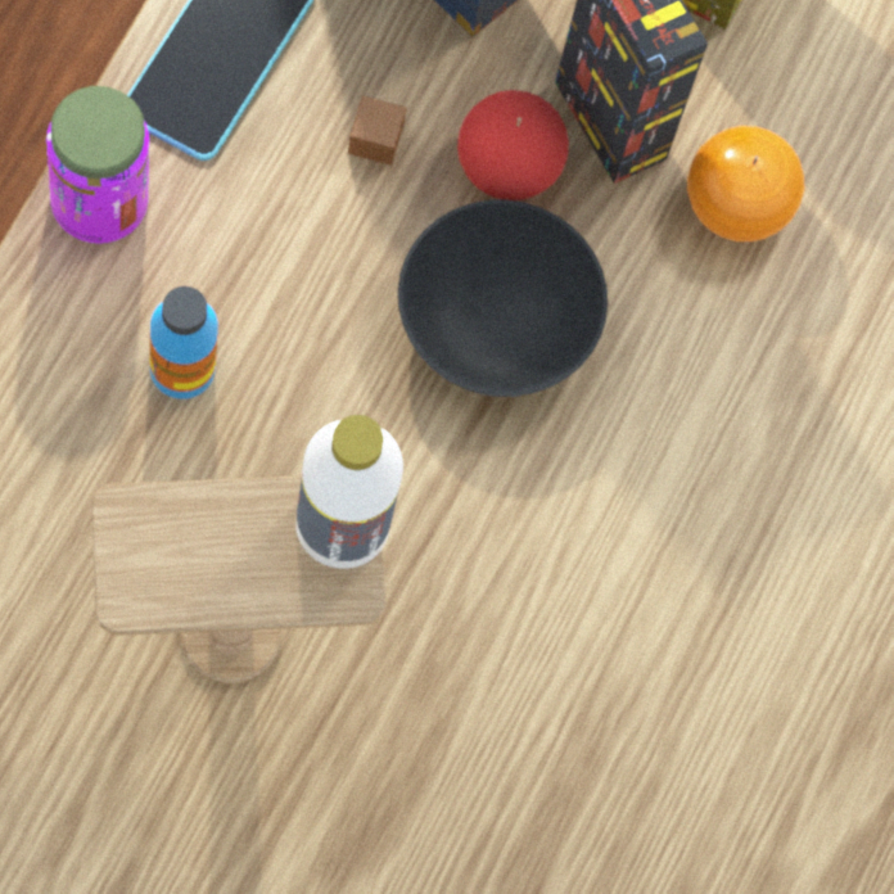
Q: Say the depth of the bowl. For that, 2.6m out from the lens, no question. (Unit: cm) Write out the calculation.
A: Distance from the camera ~ 260.0 cm (given)
Answer: 260.0 cm
